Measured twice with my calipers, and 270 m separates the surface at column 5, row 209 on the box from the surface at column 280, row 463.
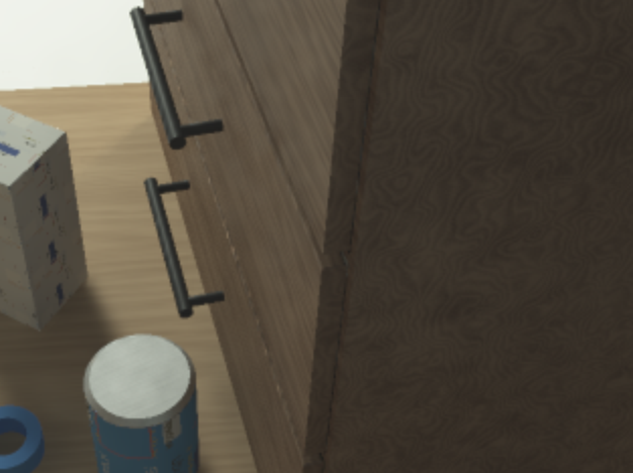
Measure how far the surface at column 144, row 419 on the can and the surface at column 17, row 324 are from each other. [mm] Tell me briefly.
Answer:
About 229 mm.
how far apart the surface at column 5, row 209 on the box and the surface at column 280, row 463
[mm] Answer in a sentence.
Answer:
I think there's been a mix-up: it looks like 270 mm, not 270 m.
